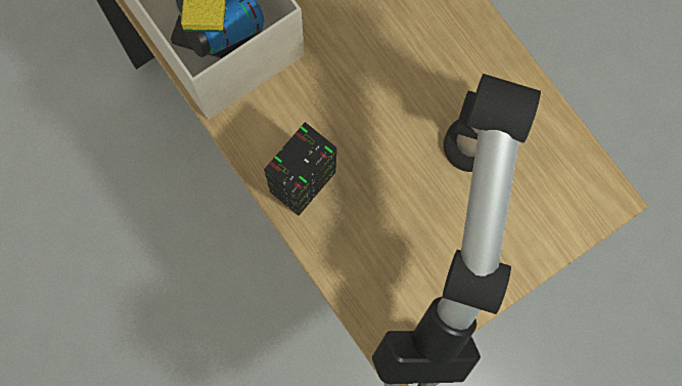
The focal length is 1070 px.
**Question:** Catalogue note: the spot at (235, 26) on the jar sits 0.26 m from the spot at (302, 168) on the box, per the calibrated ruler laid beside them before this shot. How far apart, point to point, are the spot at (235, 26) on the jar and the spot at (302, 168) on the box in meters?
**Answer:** 0.26

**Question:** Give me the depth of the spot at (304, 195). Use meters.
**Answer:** 1.66

